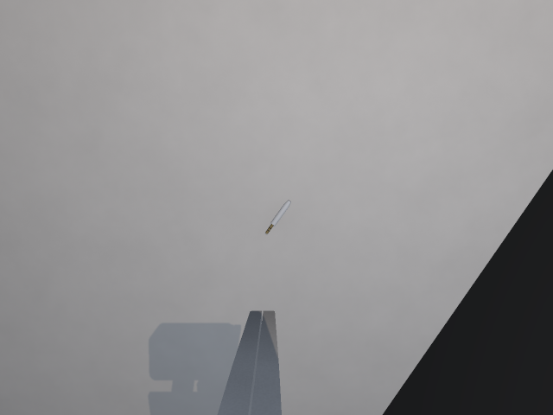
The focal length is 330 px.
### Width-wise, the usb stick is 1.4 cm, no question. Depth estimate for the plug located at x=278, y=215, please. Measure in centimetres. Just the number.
38

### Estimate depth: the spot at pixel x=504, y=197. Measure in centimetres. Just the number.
38.4

